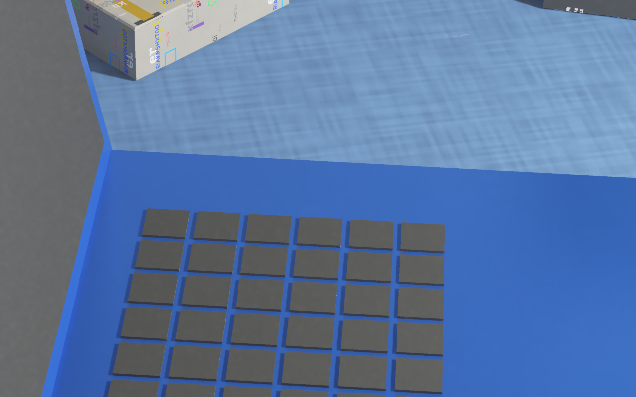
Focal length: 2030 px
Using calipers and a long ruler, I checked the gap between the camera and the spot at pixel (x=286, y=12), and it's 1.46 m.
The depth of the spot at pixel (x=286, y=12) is 1.46 m.
